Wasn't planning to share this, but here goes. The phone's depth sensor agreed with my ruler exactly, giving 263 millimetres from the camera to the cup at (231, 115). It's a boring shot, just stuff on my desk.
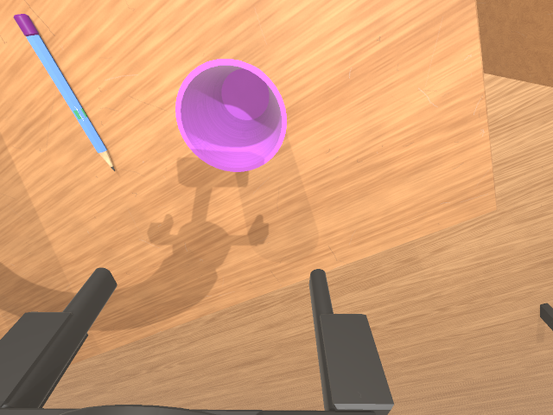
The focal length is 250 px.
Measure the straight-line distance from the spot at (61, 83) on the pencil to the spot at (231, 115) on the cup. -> Approx. 167 millimetres.
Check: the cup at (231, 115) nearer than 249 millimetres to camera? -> Nope.
